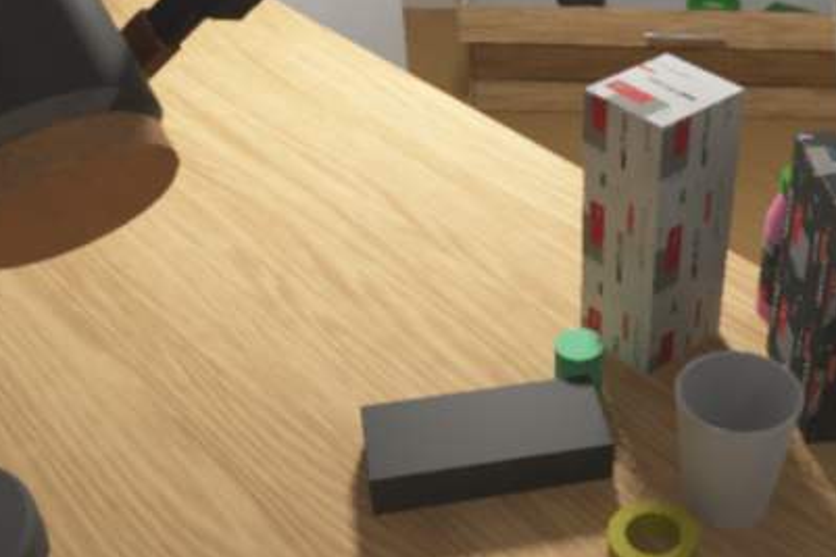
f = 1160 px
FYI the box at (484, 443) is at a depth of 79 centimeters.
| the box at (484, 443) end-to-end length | 16.4 centimeters |
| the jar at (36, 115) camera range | 38.9 centimeters |
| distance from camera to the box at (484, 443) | 79 centimeters |
